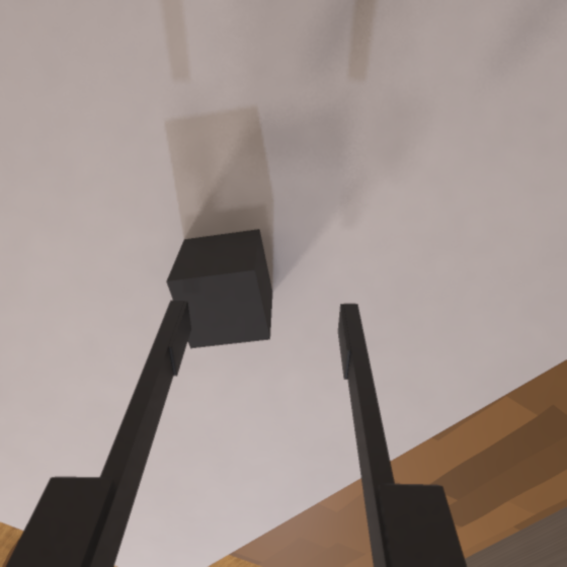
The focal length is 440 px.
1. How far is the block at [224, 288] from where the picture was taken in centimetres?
19.7 centimeters
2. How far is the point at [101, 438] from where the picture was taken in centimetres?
31.8 centimeters
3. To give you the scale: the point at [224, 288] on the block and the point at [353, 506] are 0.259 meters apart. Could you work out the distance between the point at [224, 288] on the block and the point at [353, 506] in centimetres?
25.9 centimeters
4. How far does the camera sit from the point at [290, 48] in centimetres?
17.9 centimeters
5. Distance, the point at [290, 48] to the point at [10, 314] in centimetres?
21 centimeters
